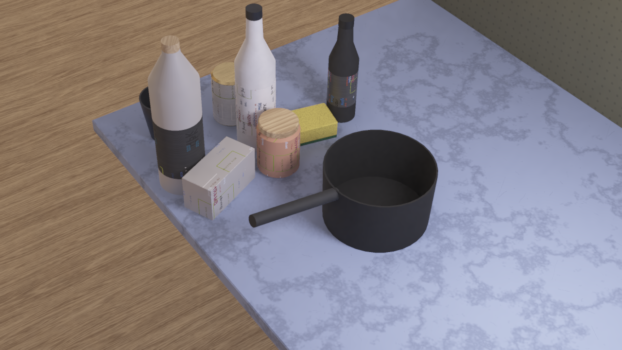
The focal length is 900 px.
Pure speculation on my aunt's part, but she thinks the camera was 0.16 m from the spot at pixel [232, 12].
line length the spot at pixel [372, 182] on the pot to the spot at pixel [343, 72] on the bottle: 0.22 m.
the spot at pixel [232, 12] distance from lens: 3.67 m.
